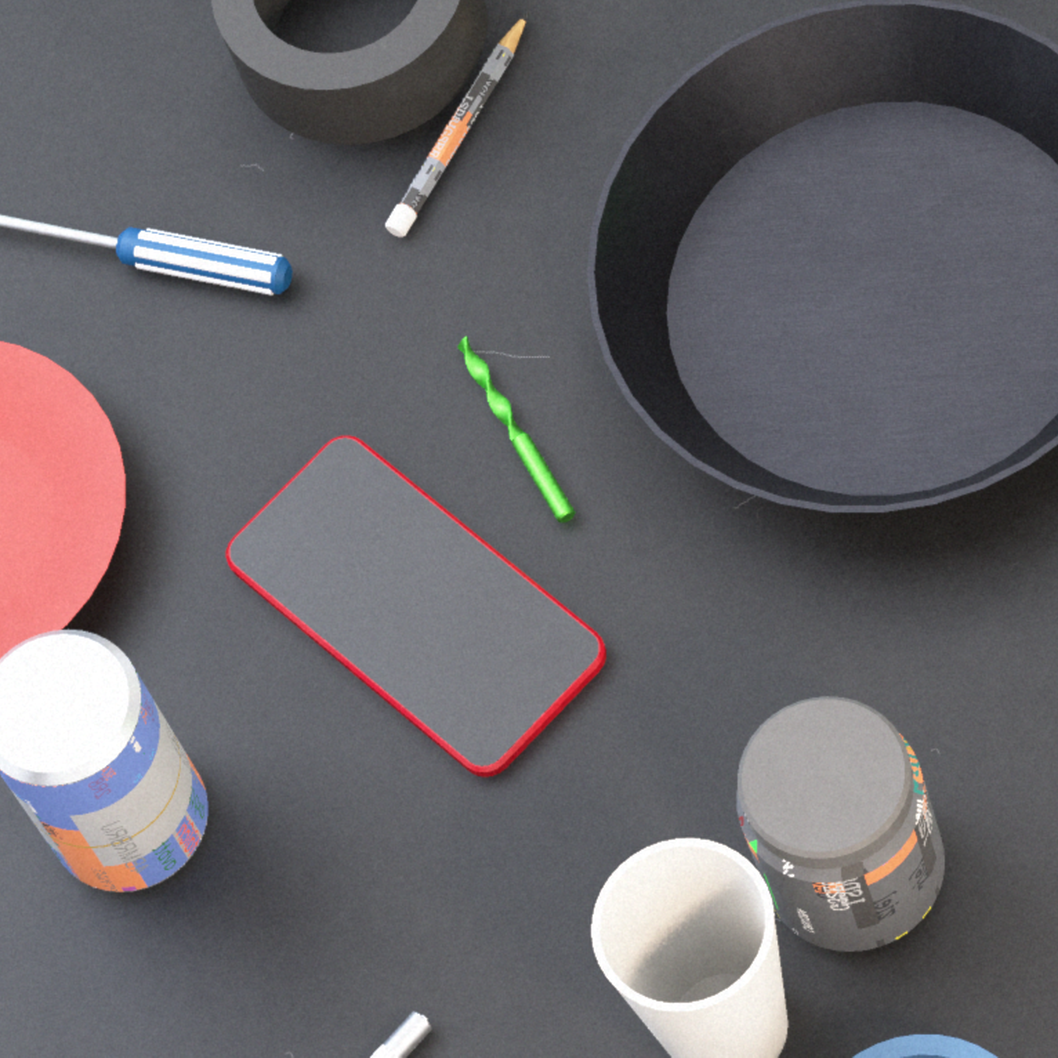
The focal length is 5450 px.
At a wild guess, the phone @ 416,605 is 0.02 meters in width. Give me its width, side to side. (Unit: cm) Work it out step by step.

Distance: about 224.3 cm
Endpoints: (356, 675), (475, 533)
Span in pixels = sqrt((475 - 356)^2 + (675 - 533)^2) = 185 px
Real span = distance * span in pixels / focal length = 224.3 * 185 / 5450 = 7.6 cm
